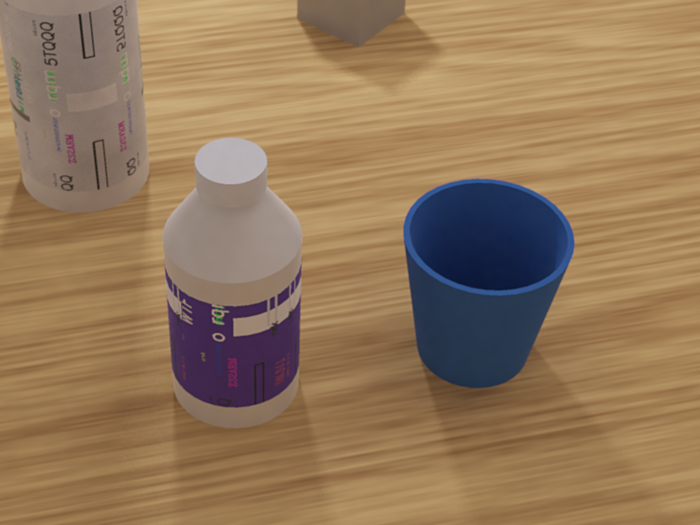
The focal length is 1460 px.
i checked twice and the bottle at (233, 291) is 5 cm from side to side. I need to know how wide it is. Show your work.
Actual size ≈ 5.0 cm (given)
There's nothing to calculate: the width is 5.0 cm.
